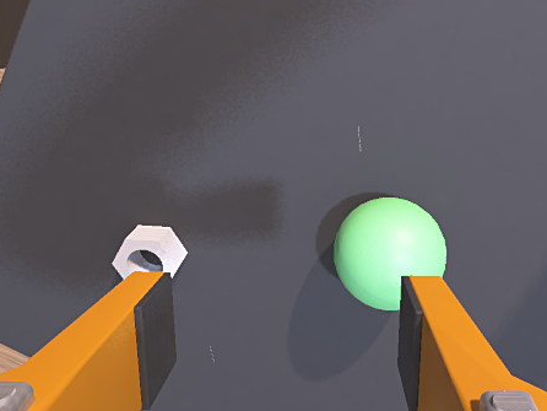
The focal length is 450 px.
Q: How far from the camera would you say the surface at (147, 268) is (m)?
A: 0.332 m
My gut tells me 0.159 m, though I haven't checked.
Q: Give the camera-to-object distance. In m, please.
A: 0.332 m
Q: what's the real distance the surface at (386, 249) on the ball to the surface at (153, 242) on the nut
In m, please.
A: 0.153 m
